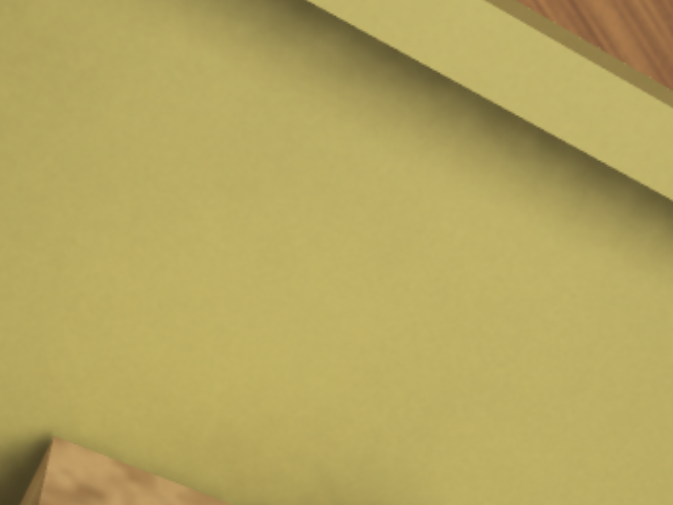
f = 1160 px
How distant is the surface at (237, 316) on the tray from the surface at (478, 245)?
Approximately 3 centimeters.
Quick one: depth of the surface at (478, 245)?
Roughly 12 centimeters from the viewpoint.
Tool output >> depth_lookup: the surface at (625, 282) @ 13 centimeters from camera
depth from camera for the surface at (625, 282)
13 centimeters.
